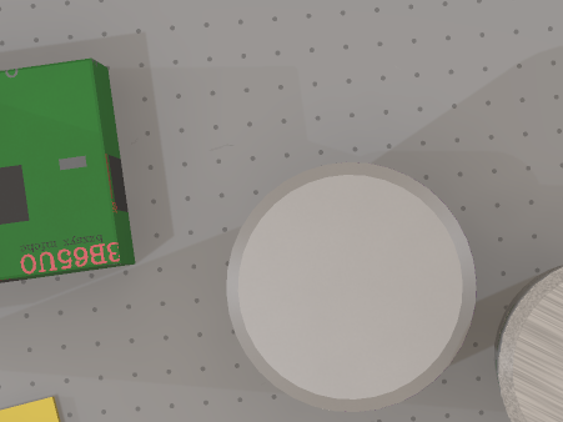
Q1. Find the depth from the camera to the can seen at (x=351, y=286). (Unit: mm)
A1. 511 millimeters

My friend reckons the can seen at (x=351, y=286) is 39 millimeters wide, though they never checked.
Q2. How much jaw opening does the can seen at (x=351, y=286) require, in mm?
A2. 73 millimeters

